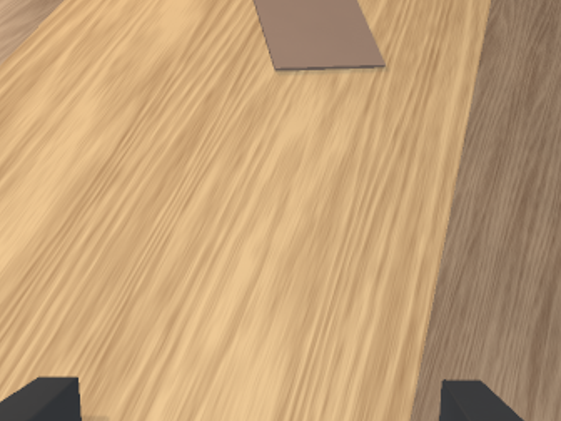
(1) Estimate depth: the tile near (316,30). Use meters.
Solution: approx. 0.309 m
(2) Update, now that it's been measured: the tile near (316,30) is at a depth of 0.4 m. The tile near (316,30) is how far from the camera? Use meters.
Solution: 0.4 m
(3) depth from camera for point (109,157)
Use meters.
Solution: approx. 0.31 m
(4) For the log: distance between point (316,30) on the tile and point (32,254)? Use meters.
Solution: approx. 0.26 m
